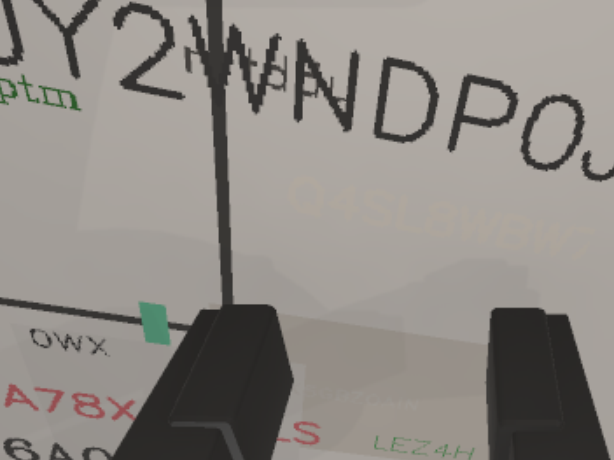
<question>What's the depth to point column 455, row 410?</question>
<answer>0.113 m.</answer>
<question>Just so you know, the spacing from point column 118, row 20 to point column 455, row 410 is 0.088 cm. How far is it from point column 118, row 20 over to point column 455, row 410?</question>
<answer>That 0.088 cm doesn't fit this picture. I'd estimate 0.088 m.</answer>
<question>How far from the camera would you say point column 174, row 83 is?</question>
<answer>0.083 m.</answer>
